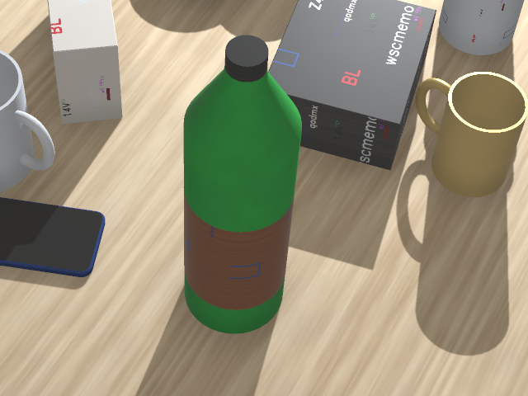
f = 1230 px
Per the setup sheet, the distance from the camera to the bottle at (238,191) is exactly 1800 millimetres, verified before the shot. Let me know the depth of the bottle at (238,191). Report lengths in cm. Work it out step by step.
Depth ≈ 180.0 cm, as given
Answer: 180.0 cm
